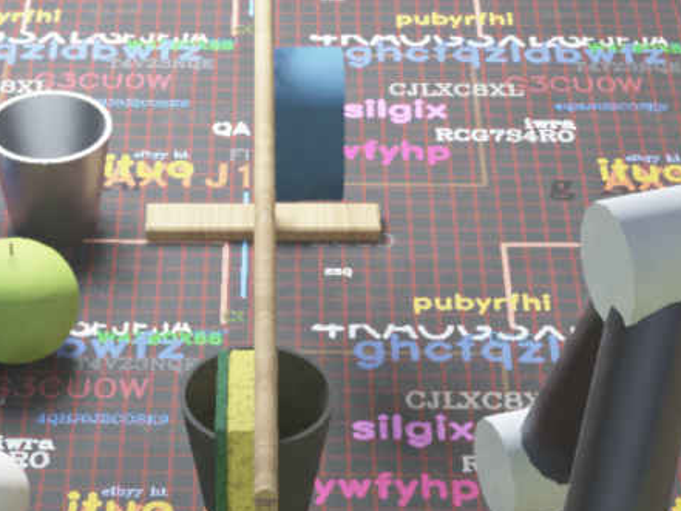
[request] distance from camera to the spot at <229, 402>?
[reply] About 1186 millimeters.
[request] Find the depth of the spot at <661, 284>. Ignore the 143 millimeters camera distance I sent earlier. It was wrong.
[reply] About 1020 millimeters.
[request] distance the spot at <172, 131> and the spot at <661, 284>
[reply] About 748 millimeters.
